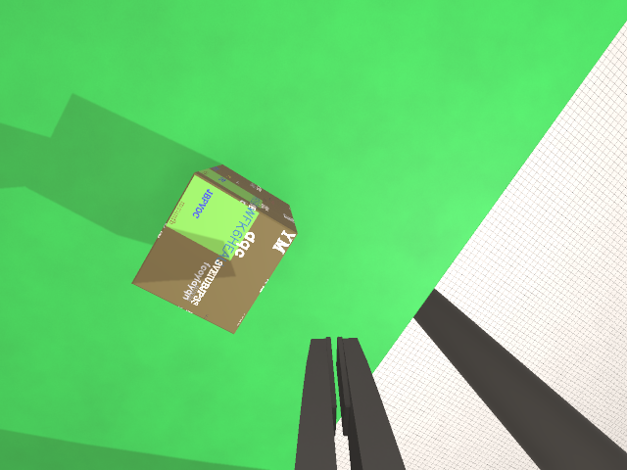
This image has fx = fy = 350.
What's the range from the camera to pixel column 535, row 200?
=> 49.8 in
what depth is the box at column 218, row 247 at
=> 6.9 in
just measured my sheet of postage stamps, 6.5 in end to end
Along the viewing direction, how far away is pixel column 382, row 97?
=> 10.3 in
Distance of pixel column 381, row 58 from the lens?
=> 10.1 in
